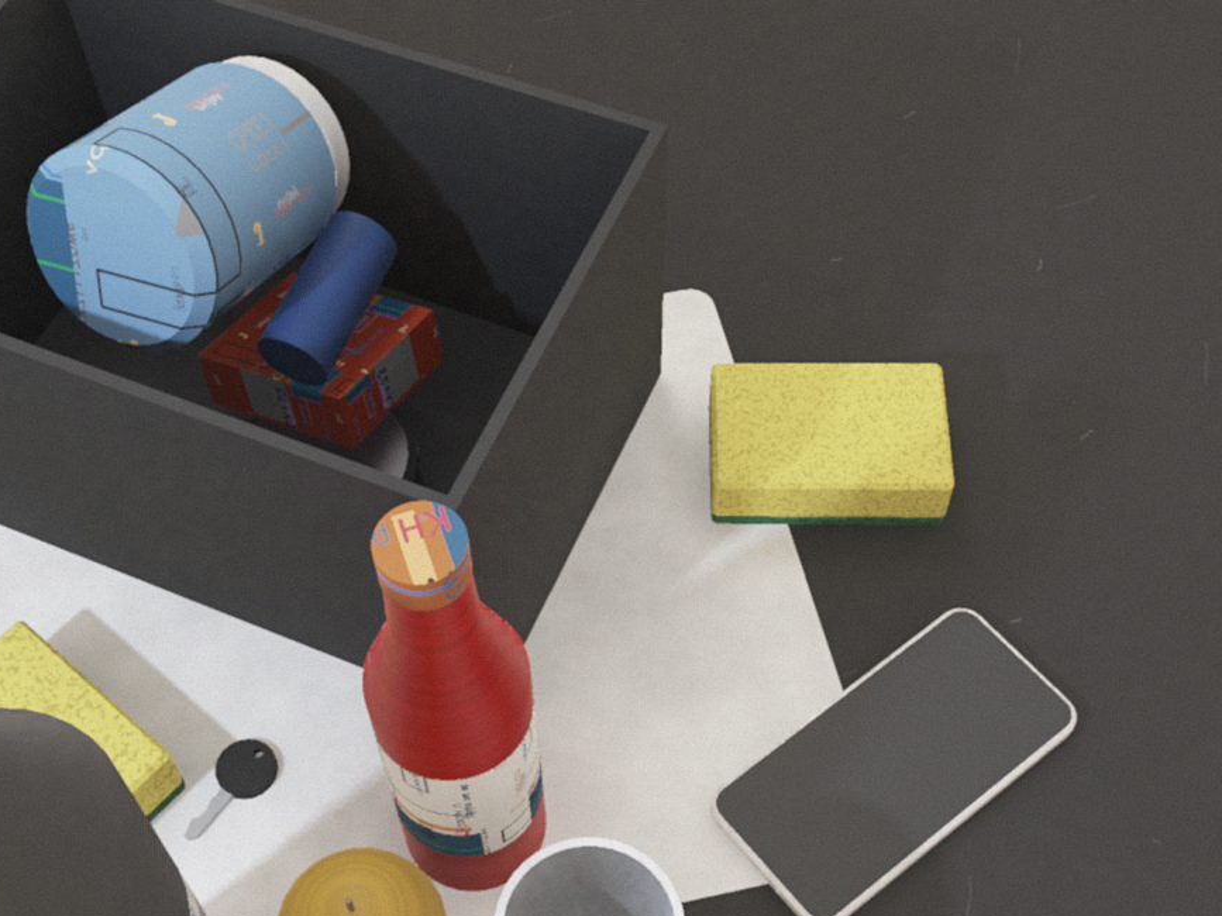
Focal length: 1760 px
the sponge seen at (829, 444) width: 7.4 cm.
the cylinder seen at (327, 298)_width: 3.2 cm.
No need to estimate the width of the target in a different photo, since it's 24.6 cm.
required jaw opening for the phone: 7.3 cm.
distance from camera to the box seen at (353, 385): 76.4 cm.
